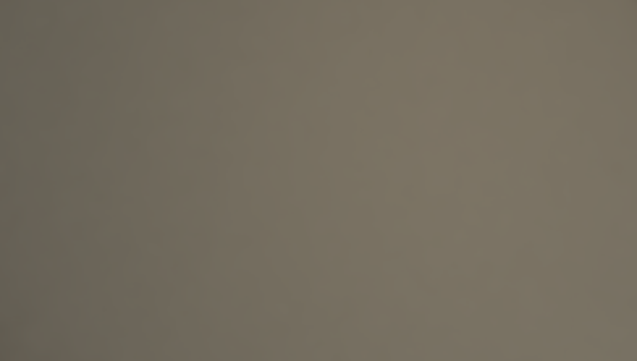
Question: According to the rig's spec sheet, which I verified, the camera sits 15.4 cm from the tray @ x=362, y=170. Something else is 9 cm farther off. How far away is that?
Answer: 24.4 cm

